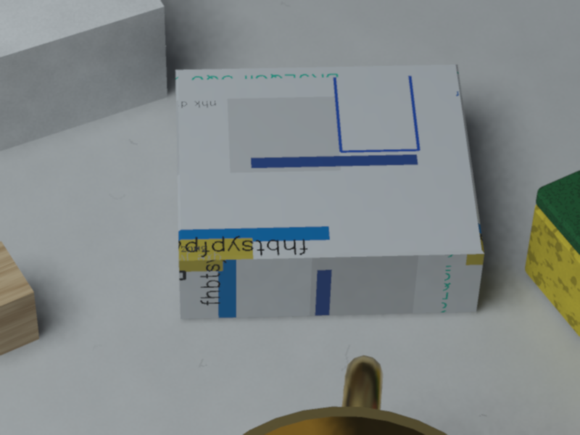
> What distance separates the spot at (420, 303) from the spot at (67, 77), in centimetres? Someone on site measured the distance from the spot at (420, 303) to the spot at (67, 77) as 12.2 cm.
12.2
